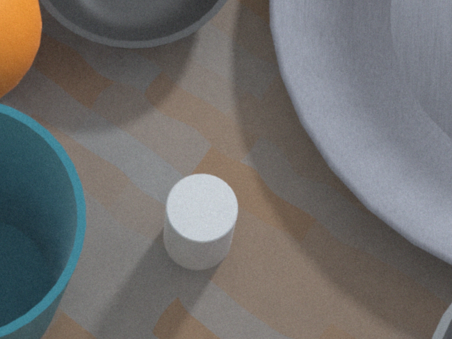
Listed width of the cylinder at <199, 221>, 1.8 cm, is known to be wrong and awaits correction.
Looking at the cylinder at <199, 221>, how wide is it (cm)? about 2.6 cm
